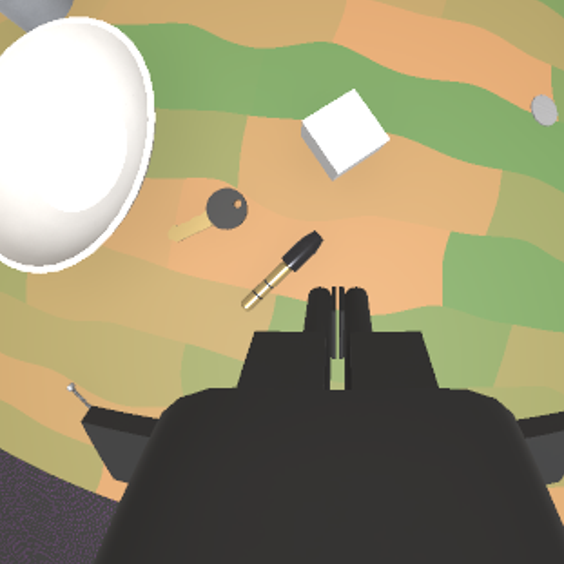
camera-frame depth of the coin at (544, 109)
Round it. 17cm
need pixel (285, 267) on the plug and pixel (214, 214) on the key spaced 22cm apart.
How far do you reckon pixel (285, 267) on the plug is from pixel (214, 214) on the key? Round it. 4cm
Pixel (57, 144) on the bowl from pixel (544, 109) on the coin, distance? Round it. 28cm
